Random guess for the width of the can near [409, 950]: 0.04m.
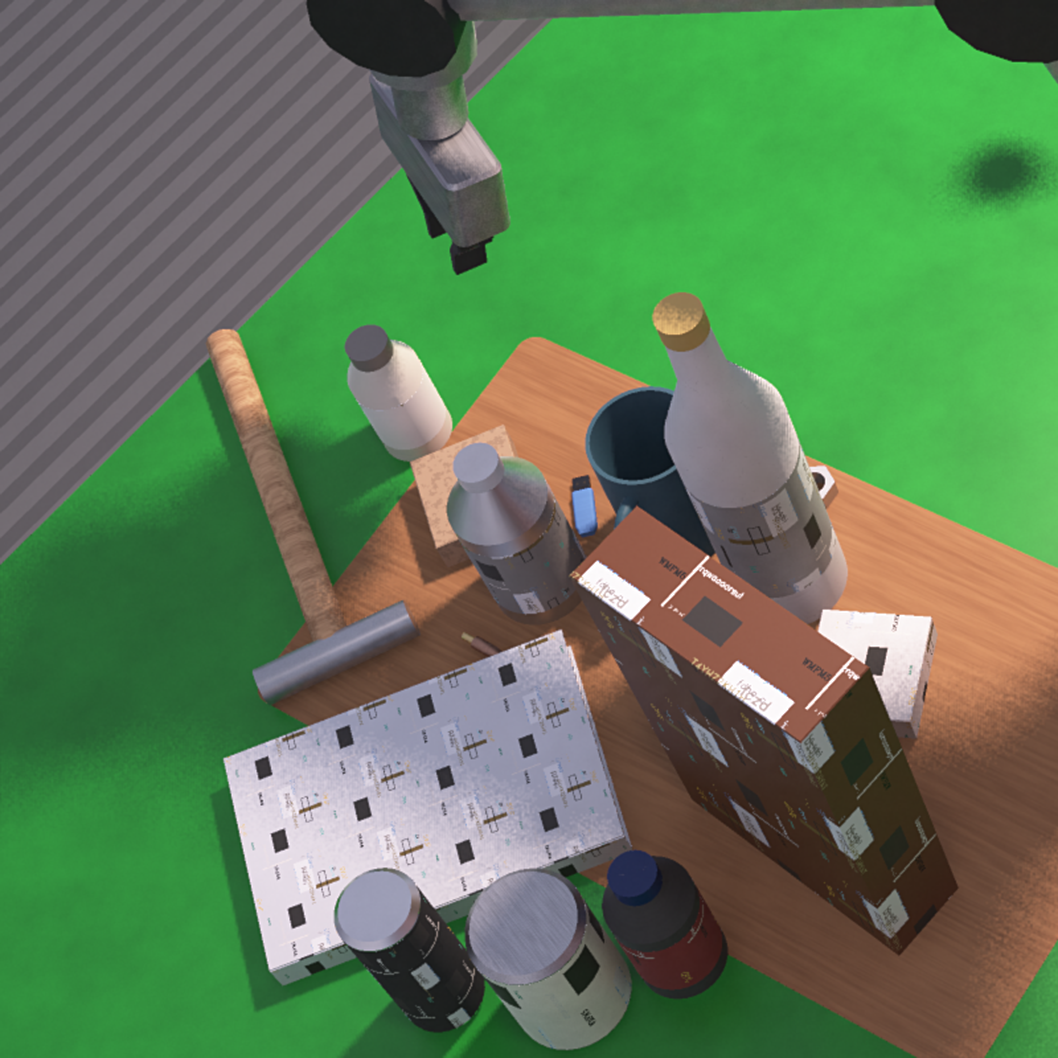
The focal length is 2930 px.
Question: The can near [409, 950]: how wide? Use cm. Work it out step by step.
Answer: Depth: about 173.1 cm
Edge pixels: (376, 978), (444, 922)
Apparent size = sqrt((444 - 376)^2 + (978 - 922)^2) = 88 px
Physical size = depth * apparent size / focal length = 173.1 * 88 / 2930 = 5.2 cm
